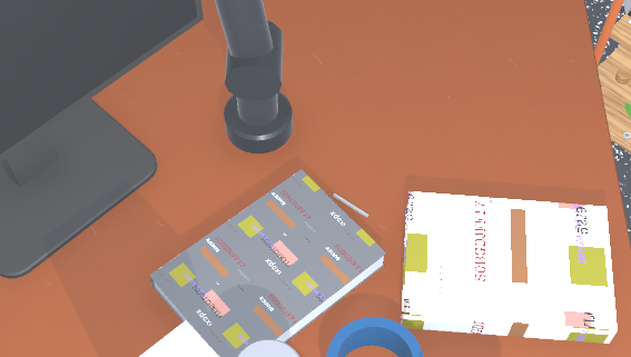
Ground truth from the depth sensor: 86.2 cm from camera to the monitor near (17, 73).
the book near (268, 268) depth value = 91.2 cm
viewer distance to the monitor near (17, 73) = 86.2 cm
